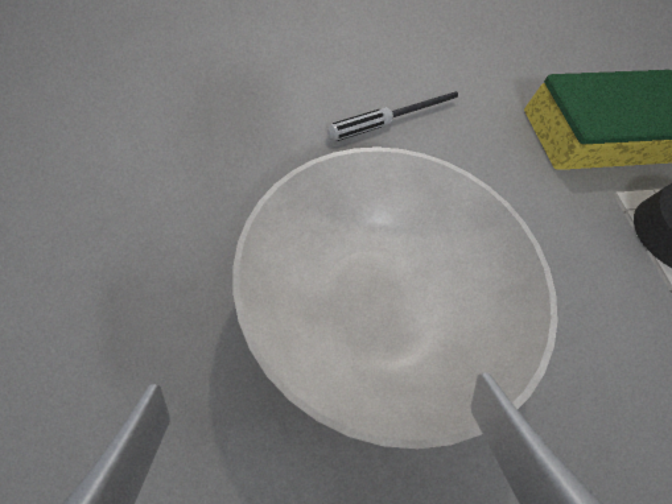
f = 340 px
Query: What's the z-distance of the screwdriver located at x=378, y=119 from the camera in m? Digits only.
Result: 0.264
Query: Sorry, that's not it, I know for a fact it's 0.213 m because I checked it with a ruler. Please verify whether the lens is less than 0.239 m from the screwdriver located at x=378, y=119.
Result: yes
